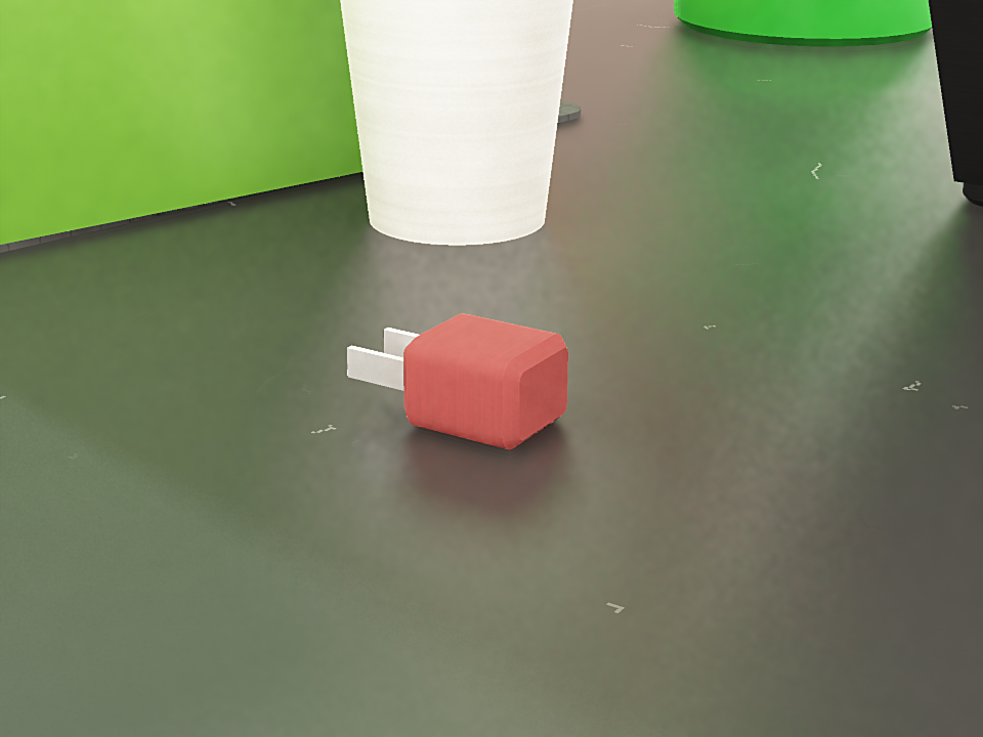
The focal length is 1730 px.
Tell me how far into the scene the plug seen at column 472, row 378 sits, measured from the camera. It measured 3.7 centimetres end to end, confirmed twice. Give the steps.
True span = 3.7 cm (given)
Endpoints: (348, 351), (567, 399)
Span in pixels = √((567 − 348)² + (399 − 351)²) = 224 px
Depth = focal length × true span ÷ span in pixels = 1730 × 3.7 ÷ 224 = 28.6 cm
